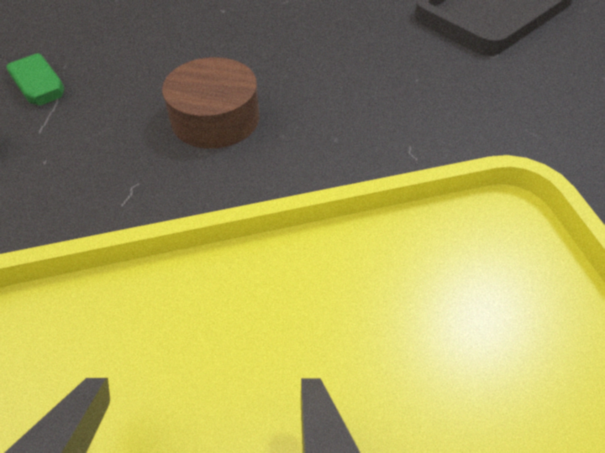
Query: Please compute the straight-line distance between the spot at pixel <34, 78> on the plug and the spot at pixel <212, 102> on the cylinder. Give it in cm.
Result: about 10.9 cm
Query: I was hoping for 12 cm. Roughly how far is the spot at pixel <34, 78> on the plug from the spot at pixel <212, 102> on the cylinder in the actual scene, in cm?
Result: about 10.9 cm
